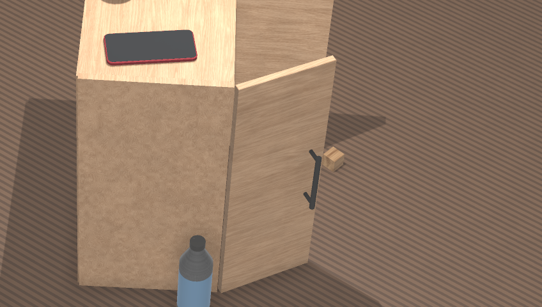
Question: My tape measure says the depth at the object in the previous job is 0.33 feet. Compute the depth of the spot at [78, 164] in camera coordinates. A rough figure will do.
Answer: approx. 10 feet

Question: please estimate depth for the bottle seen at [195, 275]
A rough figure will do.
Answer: approx. 10 feet

